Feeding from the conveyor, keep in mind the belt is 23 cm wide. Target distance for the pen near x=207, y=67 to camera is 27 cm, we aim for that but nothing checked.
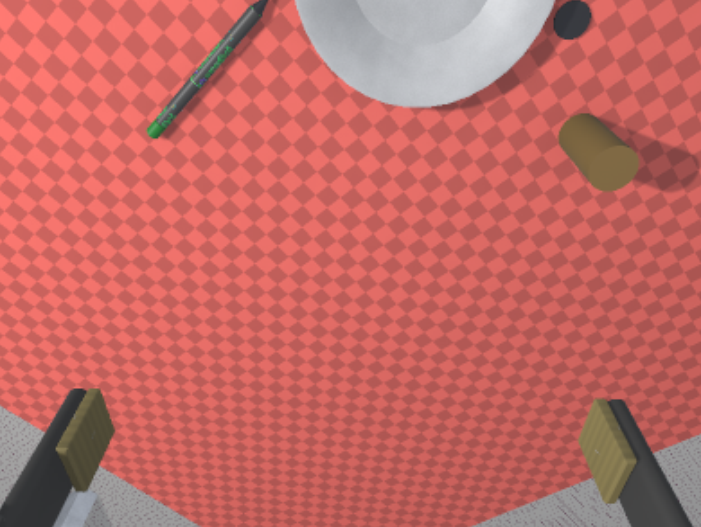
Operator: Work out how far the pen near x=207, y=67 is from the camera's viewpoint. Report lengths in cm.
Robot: About 36 cm
